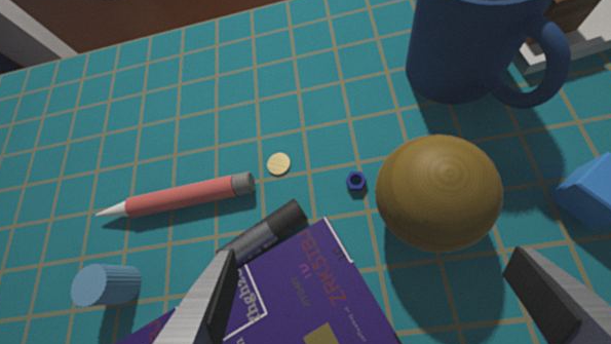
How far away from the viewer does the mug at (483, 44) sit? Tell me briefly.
I'd estimate 6in.
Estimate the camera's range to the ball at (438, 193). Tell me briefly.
Around 5in.
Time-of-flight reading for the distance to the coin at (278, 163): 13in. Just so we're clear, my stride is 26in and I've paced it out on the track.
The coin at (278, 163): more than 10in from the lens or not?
Yes.
